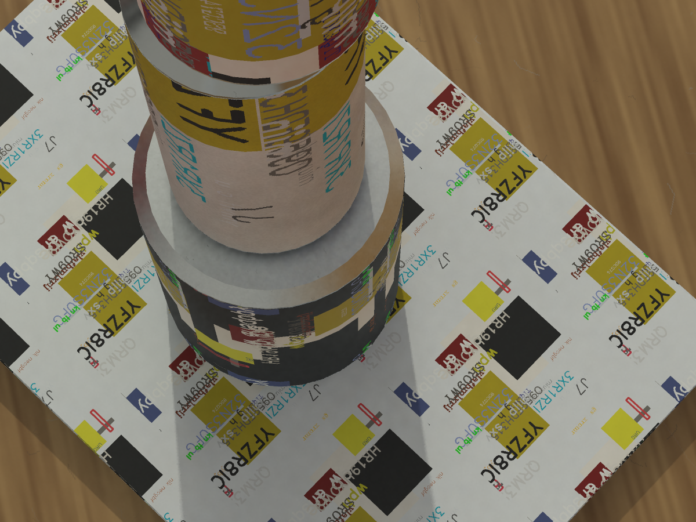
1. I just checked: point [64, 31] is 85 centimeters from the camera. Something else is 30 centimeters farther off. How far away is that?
115 centimeters.
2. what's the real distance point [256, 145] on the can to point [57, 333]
Around 25.3 centimeters.
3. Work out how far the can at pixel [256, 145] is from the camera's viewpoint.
Around 58.7 centimeters.
